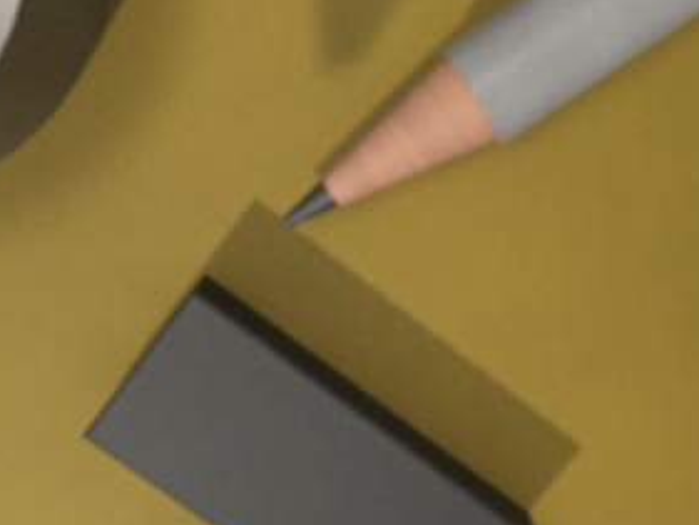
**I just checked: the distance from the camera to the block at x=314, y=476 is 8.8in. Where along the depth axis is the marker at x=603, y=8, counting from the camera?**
Approximately 8.1in

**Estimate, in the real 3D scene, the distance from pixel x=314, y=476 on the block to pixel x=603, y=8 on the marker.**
Approximately 4.2in

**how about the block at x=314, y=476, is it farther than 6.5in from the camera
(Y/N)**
Y

